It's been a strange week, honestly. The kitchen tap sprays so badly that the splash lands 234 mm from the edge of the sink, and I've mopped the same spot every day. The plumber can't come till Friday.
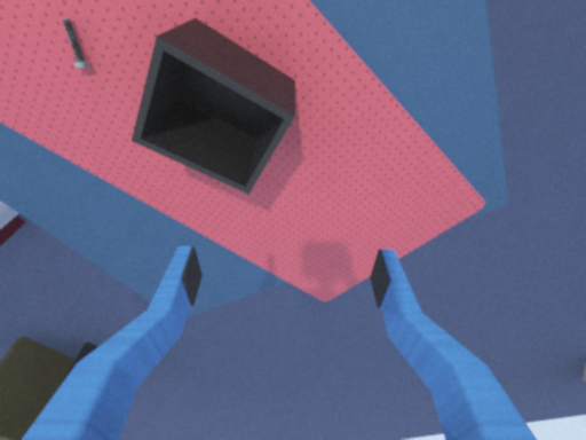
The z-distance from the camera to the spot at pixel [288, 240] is 386 mm.
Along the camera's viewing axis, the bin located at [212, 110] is 274 mm out.
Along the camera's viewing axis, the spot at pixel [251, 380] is 2538 mm out.
